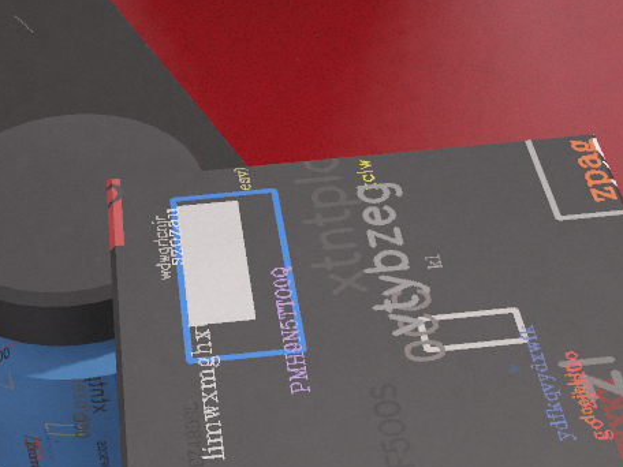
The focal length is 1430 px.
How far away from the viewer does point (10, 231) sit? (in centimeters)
roughly 28.6 cm
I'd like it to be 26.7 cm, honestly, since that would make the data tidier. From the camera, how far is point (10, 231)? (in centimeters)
roughly 28.6 cm
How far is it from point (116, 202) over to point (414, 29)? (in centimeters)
roughly 156.6 cm
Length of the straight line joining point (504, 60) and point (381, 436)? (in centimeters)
roughly 155.3 cm
